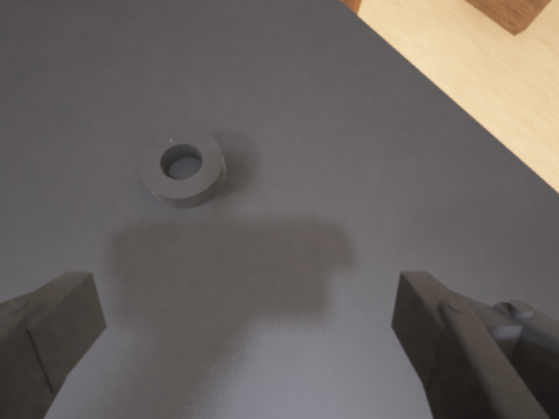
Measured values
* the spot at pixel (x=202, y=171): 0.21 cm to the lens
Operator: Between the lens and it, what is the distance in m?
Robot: That 0.21 cm doesn't fit this picture. I'd estimate 0.208 metres.
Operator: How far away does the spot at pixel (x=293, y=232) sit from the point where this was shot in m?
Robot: 0.213 metres
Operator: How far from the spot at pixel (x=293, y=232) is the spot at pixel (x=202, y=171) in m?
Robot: 0.083 metres
